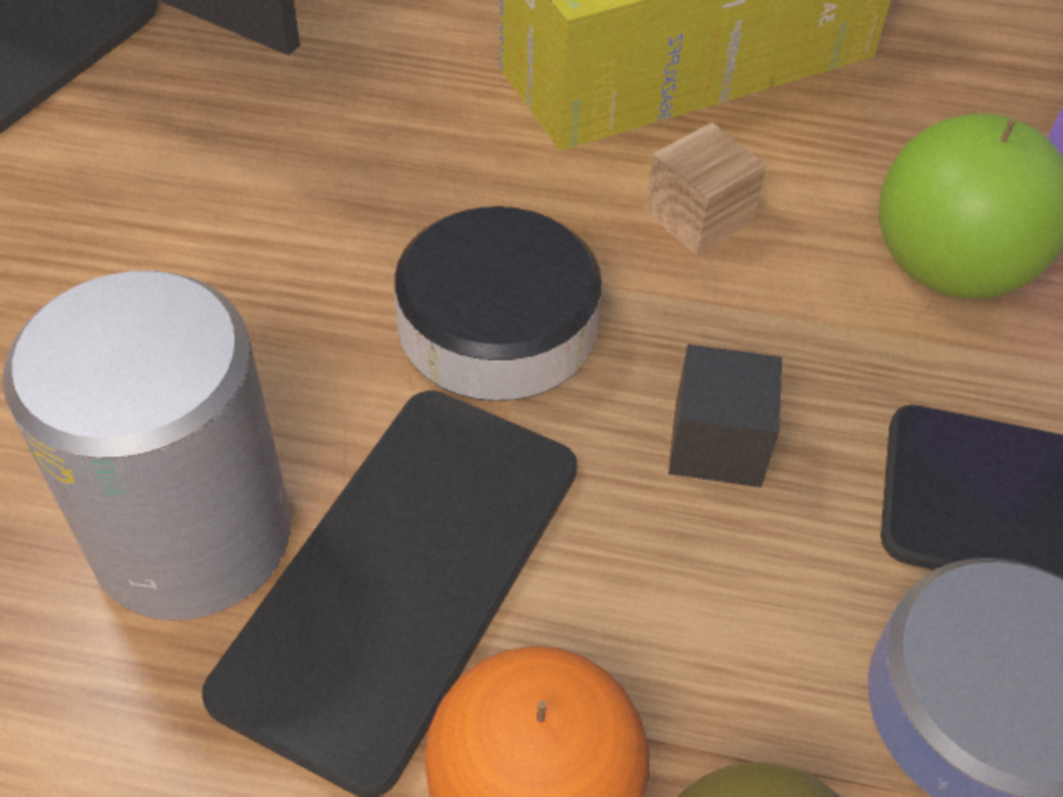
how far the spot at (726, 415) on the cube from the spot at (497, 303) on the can 102 millimetres
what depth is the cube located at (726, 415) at 453 millimetres
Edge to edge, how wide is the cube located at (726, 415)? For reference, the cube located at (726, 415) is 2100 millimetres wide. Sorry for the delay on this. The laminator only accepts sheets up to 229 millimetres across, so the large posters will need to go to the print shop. About 39 millimetres, going by the photo. Is 2100 millimetres a typo?
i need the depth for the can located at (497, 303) 487 millimetres
